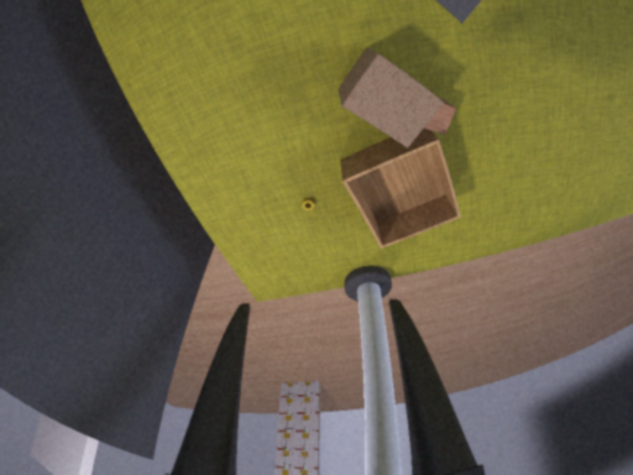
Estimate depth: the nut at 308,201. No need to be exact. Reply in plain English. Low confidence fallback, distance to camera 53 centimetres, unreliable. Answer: Depth: 42 centimetres.
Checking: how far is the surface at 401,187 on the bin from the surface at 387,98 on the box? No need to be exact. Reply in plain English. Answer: About 17 centimetres.
